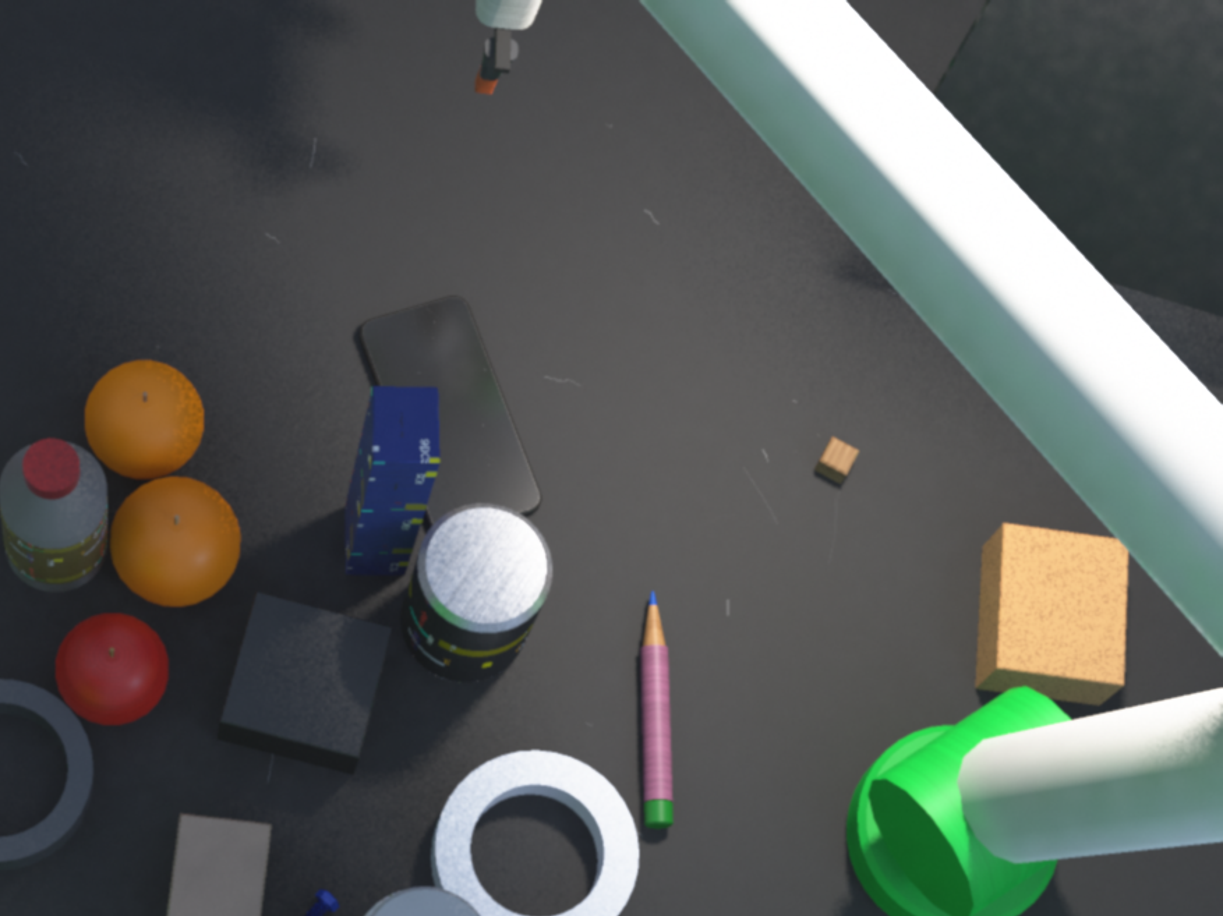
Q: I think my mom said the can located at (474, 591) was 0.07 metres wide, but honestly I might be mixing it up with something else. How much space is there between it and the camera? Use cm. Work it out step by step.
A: Actual size ≈ 7.1 cm
Opposite edges: (413, 572), (538, 614)
Apparent size = √((538 - 413)² + (614 - 572)²) = 132 px
Focal length ≈ 2900 px
Depth = focal length × actual size / apparent size = 2900 × 7.1 / 132 = 156.0 cm
